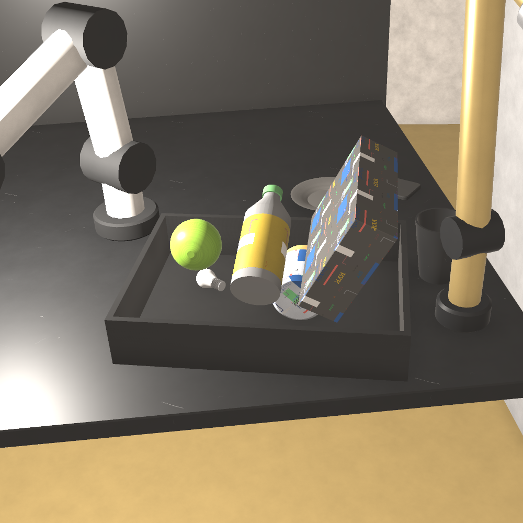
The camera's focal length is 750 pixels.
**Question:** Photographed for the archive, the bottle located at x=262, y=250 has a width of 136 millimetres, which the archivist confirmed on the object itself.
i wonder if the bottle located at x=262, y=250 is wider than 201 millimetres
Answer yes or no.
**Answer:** No.

